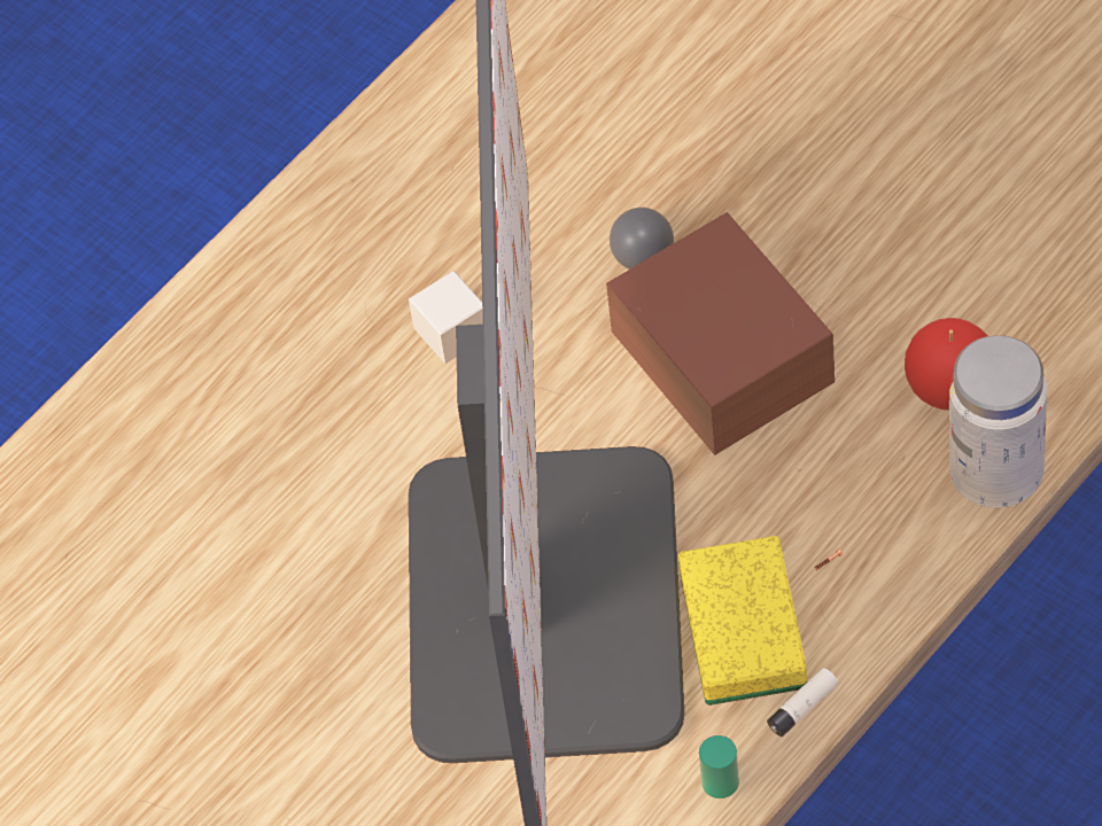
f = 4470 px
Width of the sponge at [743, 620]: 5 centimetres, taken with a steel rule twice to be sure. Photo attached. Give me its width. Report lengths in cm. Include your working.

Physical size ≈ 5.0 cm (as stated)
There's nothing to calculate: the width is 5.0 cm.
